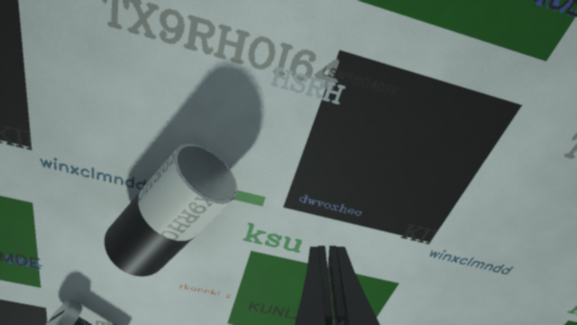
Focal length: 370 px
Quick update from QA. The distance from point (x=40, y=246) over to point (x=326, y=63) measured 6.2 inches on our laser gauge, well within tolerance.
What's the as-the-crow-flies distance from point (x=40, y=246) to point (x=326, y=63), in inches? Straight line: 6.2 inches.
